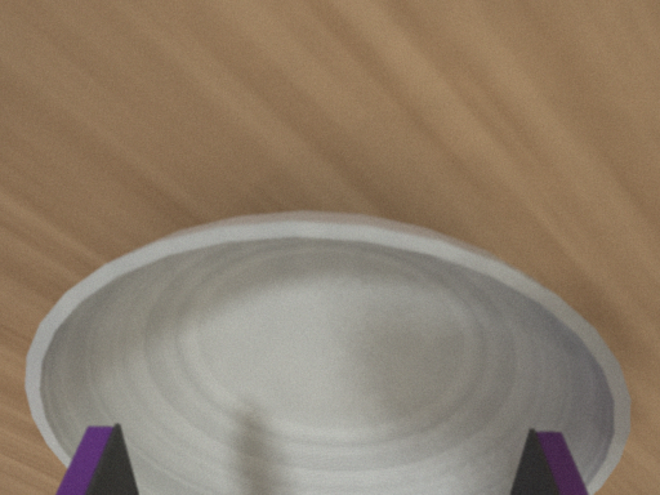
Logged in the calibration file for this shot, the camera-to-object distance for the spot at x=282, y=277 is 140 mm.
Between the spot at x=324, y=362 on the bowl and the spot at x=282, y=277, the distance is 35 mm.
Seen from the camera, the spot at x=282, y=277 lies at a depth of 140 mm.
